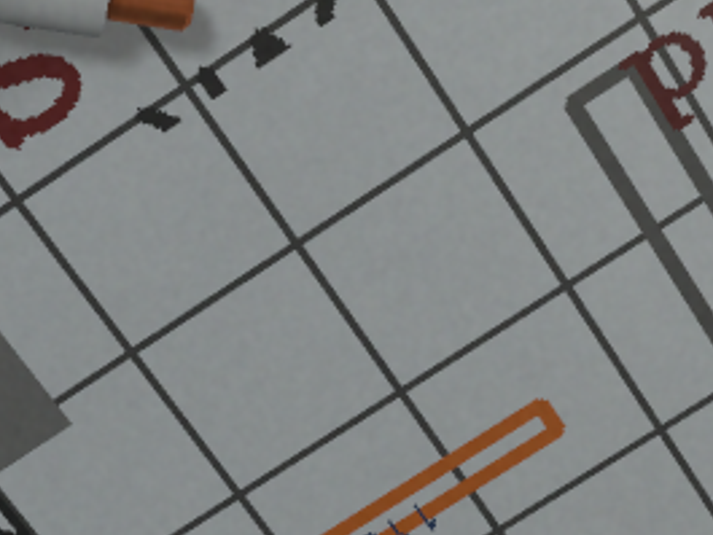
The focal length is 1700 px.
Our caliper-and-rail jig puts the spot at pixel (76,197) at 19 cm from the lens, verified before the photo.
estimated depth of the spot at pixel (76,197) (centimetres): 19
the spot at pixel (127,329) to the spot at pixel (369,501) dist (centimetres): 3.8
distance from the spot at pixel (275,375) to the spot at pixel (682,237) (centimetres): 5
